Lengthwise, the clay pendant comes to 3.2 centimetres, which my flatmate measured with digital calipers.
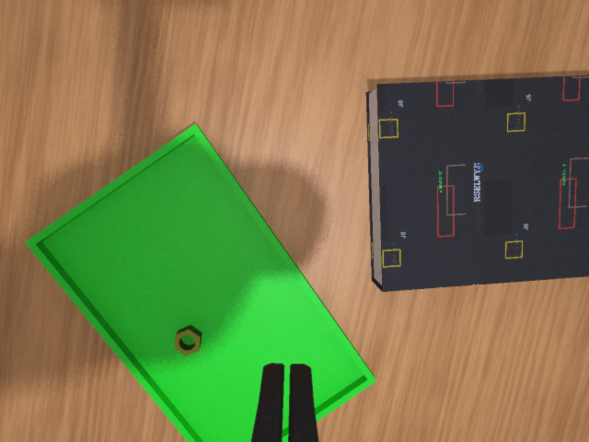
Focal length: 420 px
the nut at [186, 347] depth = 33.4 centimetres
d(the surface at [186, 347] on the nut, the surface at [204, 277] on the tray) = 5.8 centimetres
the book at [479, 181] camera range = 30.9 centimetres
